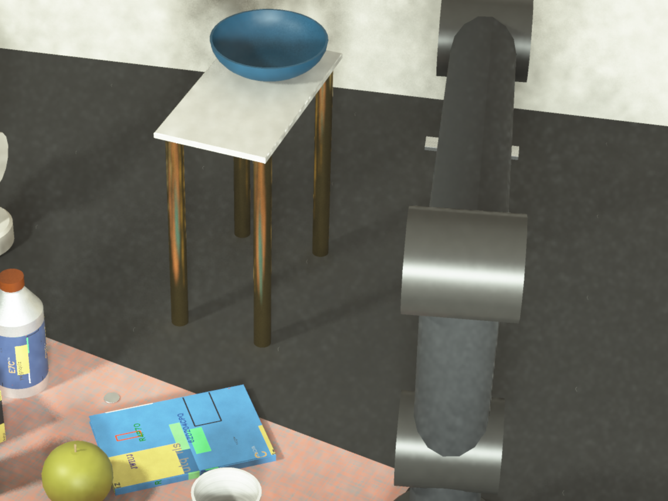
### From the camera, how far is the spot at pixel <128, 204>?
8.8 feet

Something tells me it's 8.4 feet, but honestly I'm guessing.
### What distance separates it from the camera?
8.8 feet

